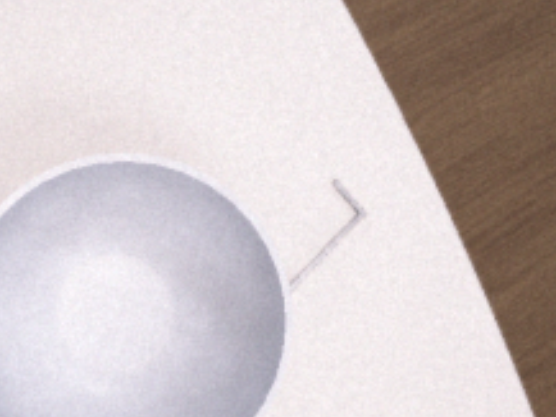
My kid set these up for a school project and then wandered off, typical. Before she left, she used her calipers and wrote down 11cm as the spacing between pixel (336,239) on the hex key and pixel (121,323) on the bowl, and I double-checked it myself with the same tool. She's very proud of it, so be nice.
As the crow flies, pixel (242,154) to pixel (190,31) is 6cm.
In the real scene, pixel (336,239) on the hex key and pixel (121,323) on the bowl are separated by 11cm, point to point.
